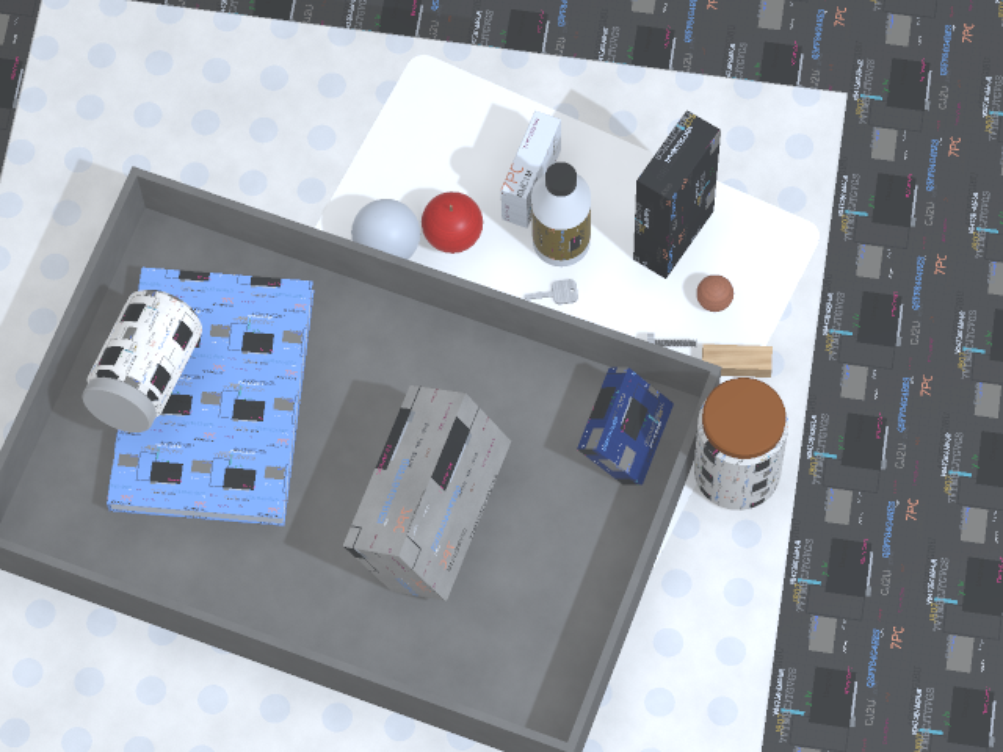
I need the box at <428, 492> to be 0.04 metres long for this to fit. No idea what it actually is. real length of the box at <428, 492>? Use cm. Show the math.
Distance ≈ 319.2 cm
Opposite edges: (389, 586), (468, 397)
Span in the image = √((468 − 389)² + (586 − 397)²) = 205 px
Focal length ≈ 3460 px
Actual span = distance × span in the image ÷ focal length = 319.2 × 205 ÷ 3460 = 18.9 cm
